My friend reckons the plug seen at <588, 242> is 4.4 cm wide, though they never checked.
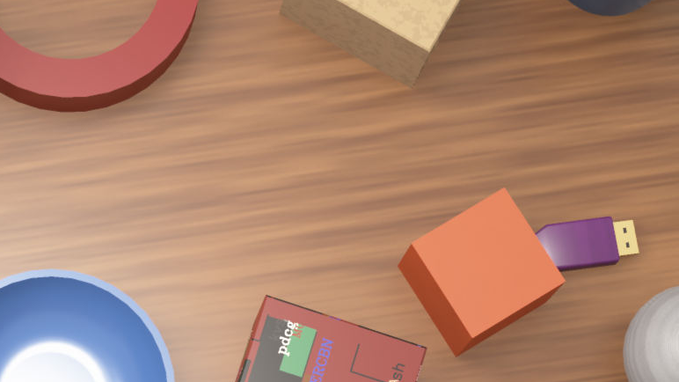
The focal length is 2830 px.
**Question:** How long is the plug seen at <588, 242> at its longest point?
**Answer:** approx. 3.8 cm

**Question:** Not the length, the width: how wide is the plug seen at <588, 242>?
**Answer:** approx. 2 cm

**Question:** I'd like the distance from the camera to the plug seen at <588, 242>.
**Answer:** approx. 115.9 cm

